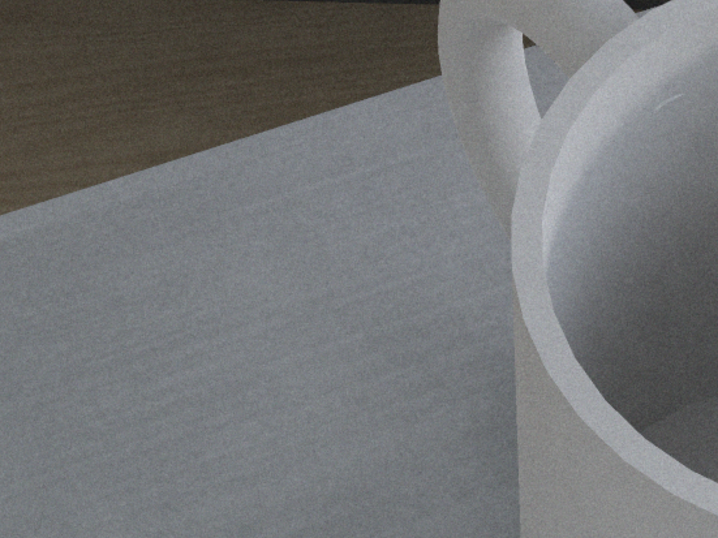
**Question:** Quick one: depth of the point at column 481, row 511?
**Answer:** The range from the camera to the point at column 481, row 511 is 35.2 centimetres.

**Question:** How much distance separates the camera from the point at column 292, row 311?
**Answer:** The depth of the point at column 292, row 311 is 37 centimetres.

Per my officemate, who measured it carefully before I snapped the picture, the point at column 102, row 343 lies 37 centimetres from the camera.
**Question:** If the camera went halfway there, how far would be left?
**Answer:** That would be 18.5 centimetres.

